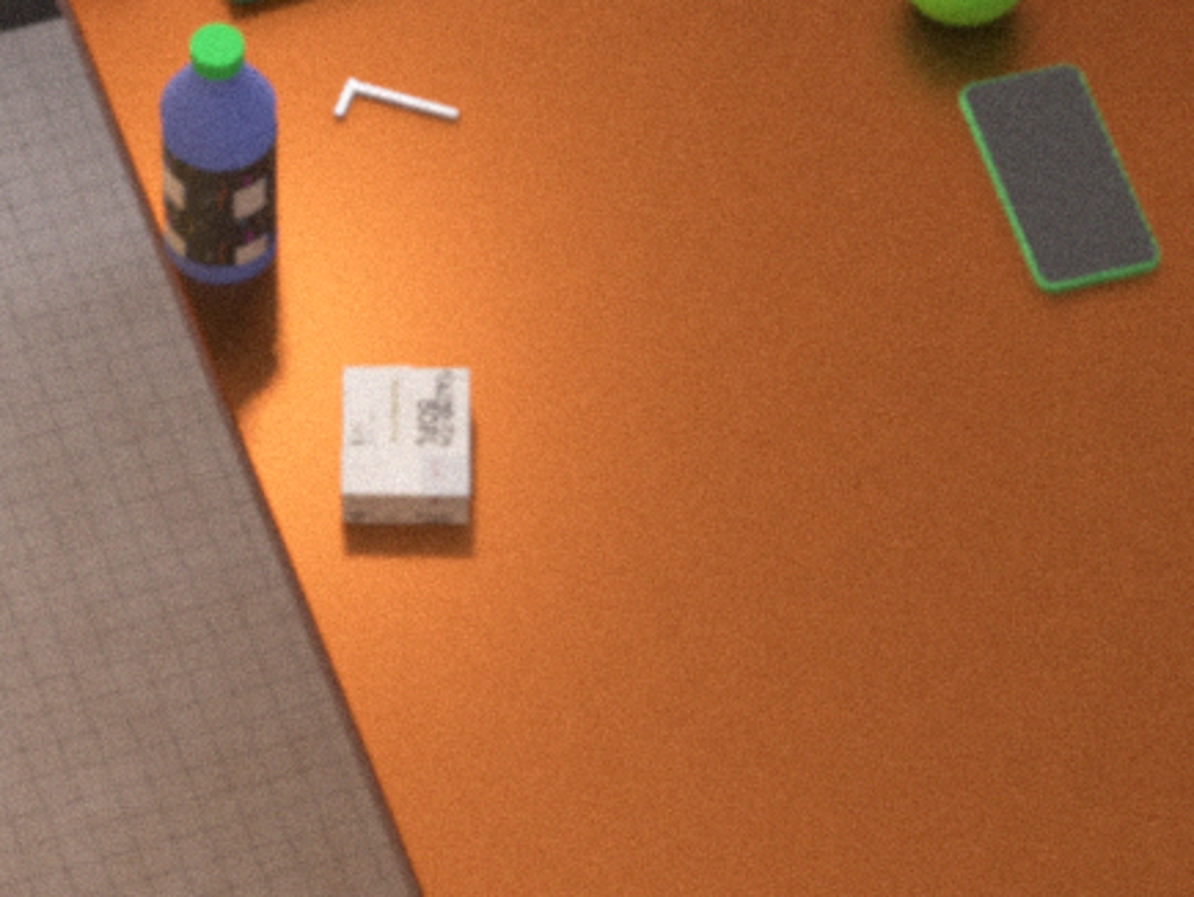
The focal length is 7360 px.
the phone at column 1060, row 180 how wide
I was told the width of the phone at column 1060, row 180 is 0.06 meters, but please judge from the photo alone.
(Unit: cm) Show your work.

Depth ≈ 421.6 cm
Endpoints: (1001, 203), (1115, 154)
Apparent span = √((1115 − 1001)² + (203 − 154)²) = 124 px
Real span = depth × apparent span ÷ focal length = 421.6 × 124 ÷ 7360 = 7.1 cm
